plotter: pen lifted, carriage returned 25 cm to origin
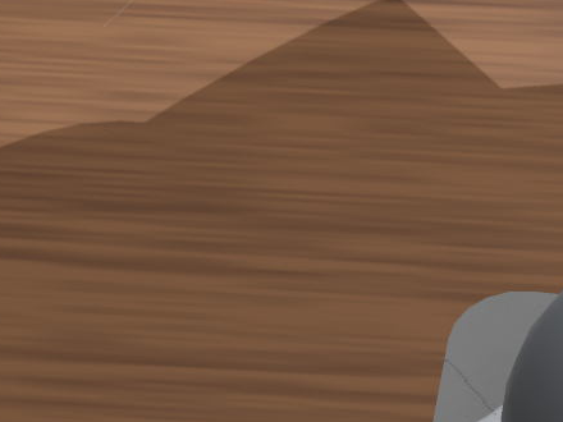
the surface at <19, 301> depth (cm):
52
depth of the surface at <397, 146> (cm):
54
